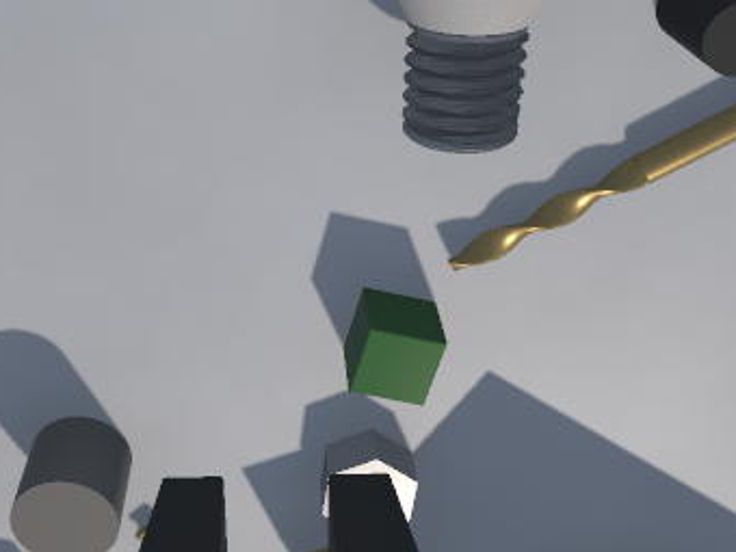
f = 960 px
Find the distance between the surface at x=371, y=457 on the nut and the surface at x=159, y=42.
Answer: About 5.2 inches.
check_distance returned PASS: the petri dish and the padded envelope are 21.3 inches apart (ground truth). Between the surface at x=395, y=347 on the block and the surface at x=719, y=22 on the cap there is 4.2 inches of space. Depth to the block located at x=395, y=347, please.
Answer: About 9.9 inches.
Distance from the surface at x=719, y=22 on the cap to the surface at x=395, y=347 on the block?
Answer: 4.2 inches.
